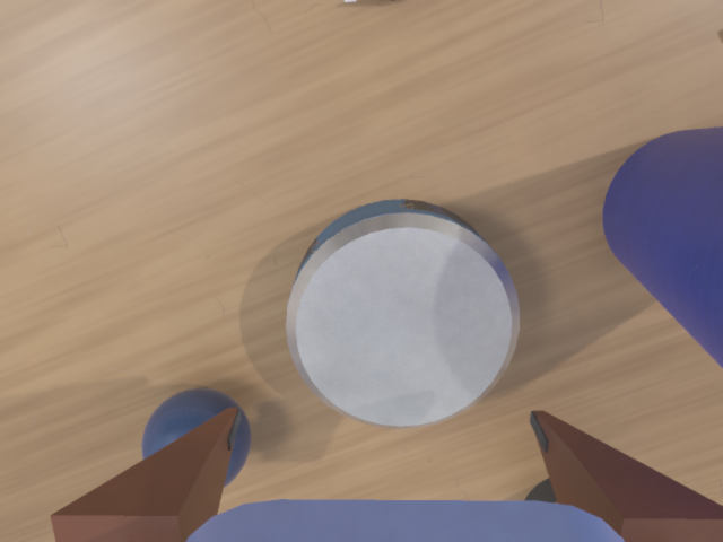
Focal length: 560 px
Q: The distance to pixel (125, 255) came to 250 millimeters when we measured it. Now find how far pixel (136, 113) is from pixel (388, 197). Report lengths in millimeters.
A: 110
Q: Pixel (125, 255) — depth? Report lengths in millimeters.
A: 250
